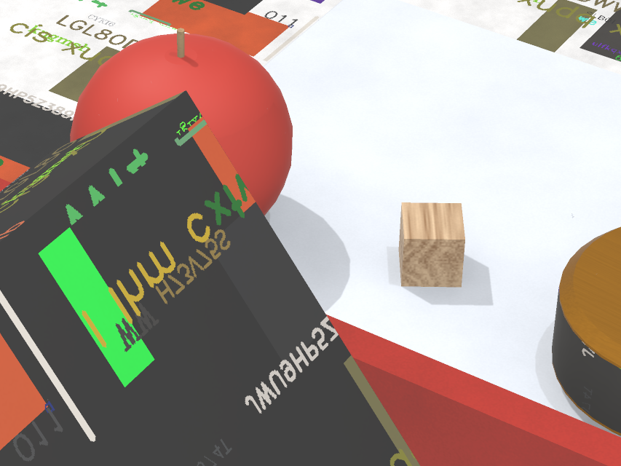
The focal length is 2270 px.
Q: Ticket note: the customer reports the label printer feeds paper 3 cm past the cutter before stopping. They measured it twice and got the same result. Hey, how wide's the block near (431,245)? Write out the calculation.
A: Depth ~ 77.0 cm
Edge pixels: (399, 244), (464, 245)
Size in pixels = sqrt((464 - 399)**2 + (245 - 244)**2) = 65 px
Physical size = depth * size in pixels / focal length = 77.0 * 65 / 2270 = 2.2 cm
